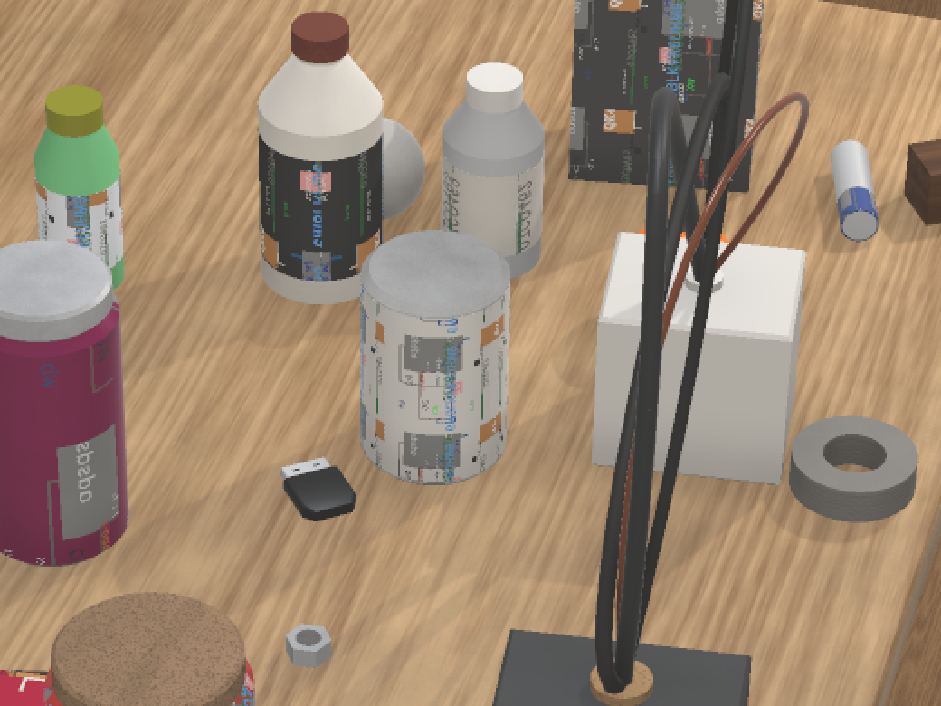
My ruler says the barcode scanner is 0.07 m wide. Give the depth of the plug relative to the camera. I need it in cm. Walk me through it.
Real size ≈ 3.0 cm
Opposite edges: (288, 497), (346, 482)
Size in pixels = √((346 − 288)² + (497 − 482)²) = 60 px
Focal length ≈ 4070 px
Depth = focal length × real size ÷ size in pixels = 4070 × 3.0 ÷ 60 = 203.5 cm
